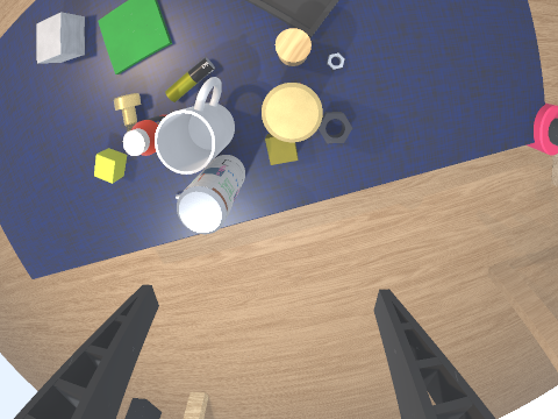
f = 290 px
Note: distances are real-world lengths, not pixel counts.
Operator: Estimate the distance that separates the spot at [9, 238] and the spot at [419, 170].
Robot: 87.9 cm
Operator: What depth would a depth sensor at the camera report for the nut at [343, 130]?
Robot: 35.4 cm
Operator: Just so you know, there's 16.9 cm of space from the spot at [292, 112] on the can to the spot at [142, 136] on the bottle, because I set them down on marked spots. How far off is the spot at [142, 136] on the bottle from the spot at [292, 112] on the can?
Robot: 16.9 cm
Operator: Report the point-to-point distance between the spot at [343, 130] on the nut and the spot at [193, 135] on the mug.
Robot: 19.6 cm
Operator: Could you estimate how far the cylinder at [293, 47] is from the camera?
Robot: 26.1 cm
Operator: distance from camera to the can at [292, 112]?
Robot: 22.7 cm
